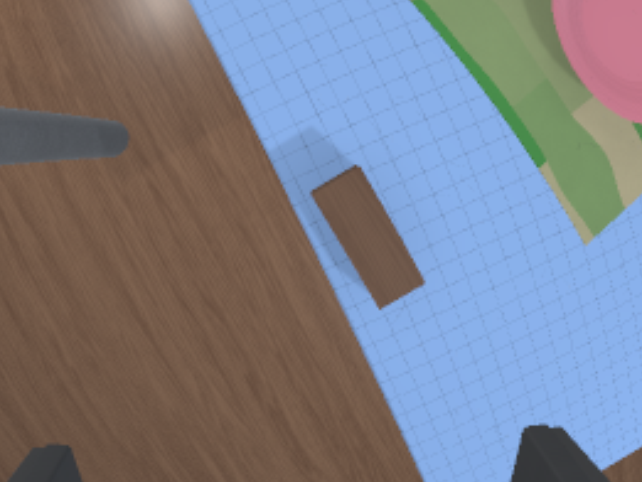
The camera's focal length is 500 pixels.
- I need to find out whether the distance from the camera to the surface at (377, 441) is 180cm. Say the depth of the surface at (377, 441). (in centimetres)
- About 127.8 centimeters.
